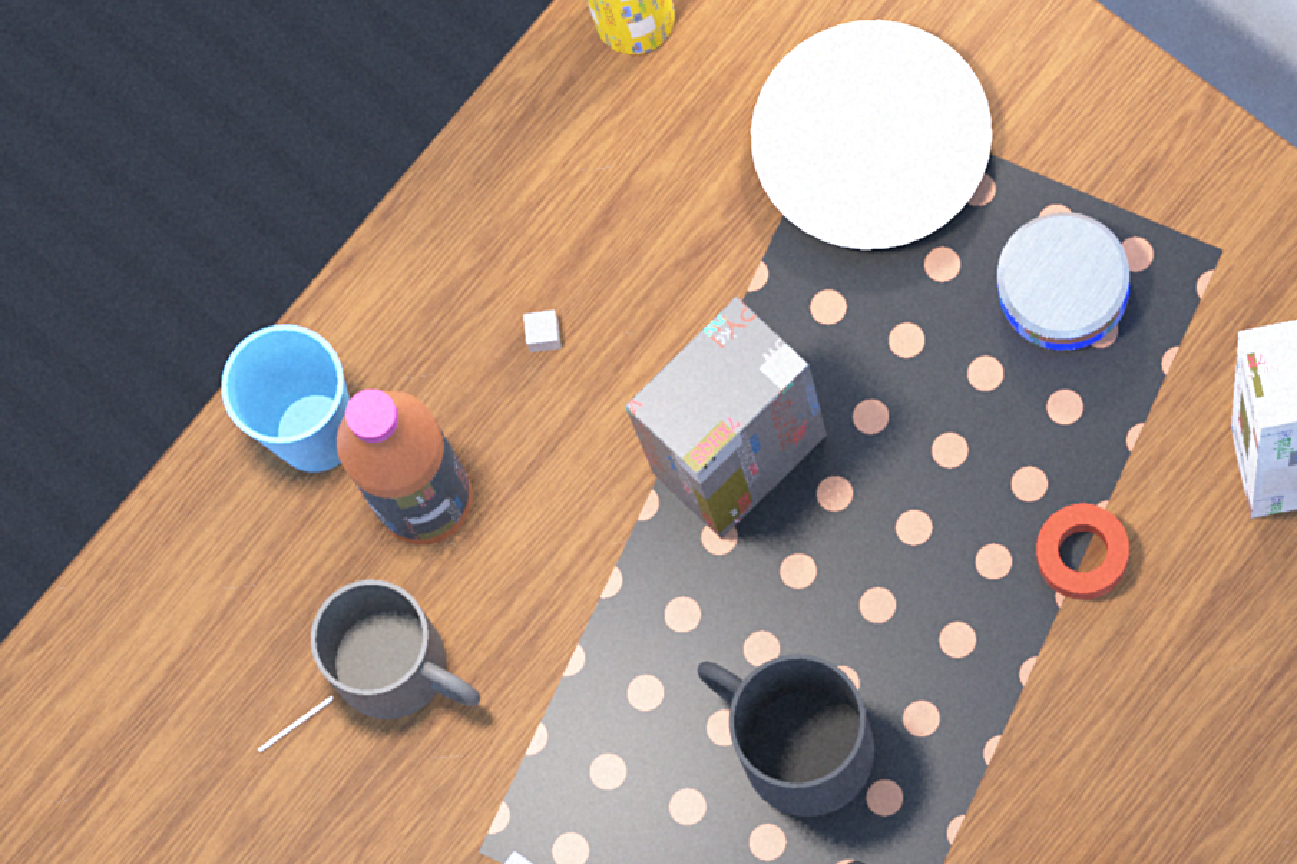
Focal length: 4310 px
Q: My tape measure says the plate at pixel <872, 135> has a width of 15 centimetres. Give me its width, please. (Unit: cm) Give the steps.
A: Real size ≈ 15.0 cm (as stated)
No estimate is needed, so the answer is 15.0 cm.
